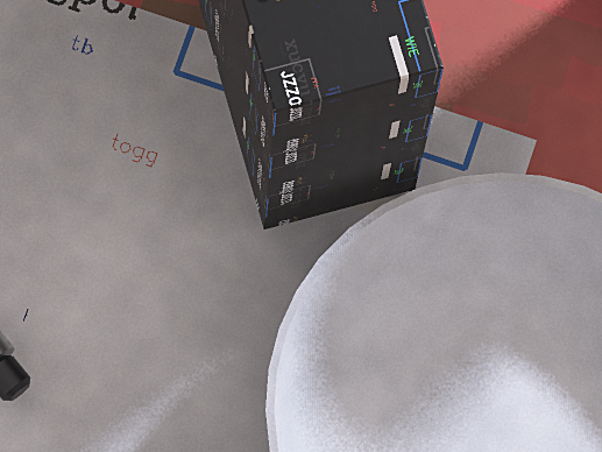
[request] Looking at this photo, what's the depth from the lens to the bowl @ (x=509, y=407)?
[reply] 142 cm.
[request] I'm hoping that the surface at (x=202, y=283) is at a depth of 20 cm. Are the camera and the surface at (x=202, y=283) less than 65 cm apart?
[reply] Nope.
